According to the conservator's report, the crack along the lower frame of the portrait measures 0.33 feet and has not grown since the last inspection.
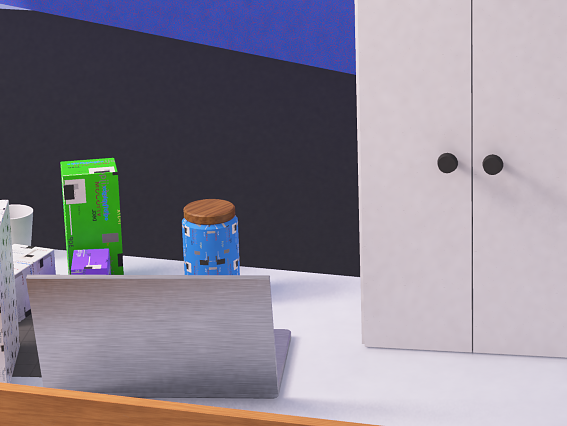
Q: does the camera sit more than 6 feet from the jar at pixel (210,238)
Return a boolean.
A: true
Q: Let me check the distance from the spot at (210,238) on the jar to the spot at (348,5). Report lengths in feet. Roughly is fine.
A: about 13 feet
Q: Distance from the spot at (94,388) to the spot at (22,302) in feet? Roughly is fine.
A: about 1 foot
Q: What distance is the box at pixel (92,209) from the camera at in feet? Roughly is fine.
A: about 10 feet
